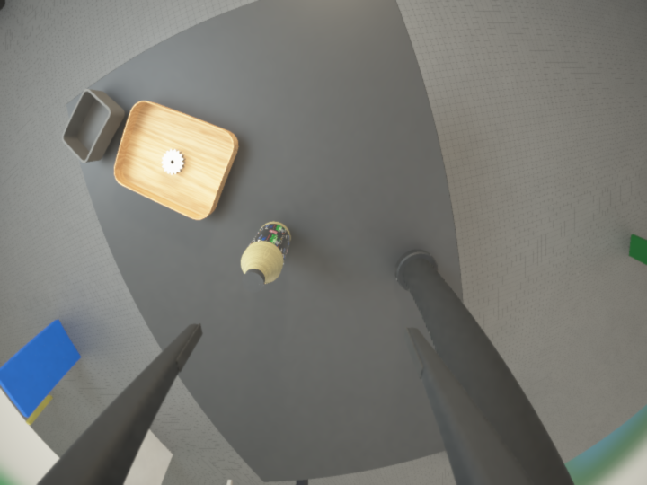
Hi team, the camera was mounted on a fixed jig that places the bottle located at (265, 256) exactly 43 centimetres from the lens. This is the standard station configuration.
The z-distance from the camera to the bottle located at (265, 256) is 43 centimetres.
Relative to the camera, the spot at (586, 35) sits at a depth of 98.1 centimetres.
